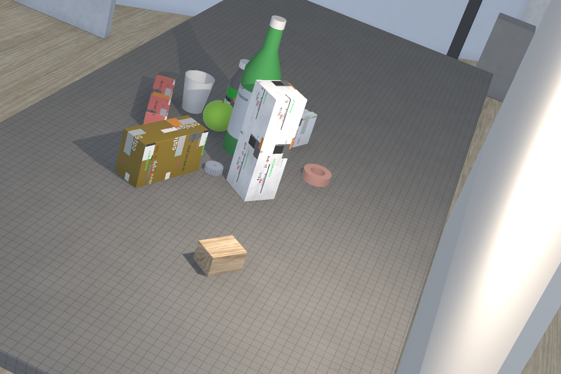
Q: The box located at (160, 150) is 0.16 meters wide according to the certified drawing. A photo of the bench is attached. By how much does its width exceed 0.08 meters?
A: 0.08 meters.
